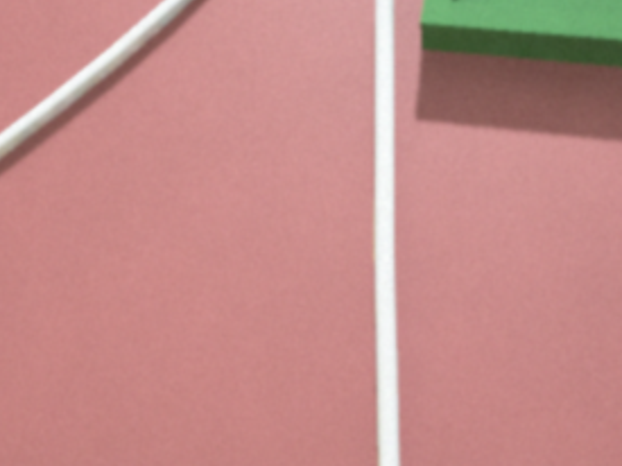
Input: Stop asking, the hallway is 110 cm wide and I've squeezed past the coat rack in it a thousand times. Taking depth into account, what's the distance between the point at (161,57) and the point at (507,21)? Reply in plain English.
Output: The direct distance between the point at (161,57) and the point at (507,21) works out to 10 cm.
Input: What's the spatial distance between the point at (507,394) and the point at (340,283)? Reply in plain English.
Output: The 3D distance between the point at (507,394) and the point at (340,283) comes to 5 cm.
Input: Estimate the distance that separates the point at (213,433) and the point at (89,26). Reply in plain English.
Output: The point at (213,433) and the point at (89,26) are 13 cm apart.
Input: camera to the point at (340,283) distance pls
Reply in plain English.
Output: The camera is separated from the point at (340,283) by 22 cm.
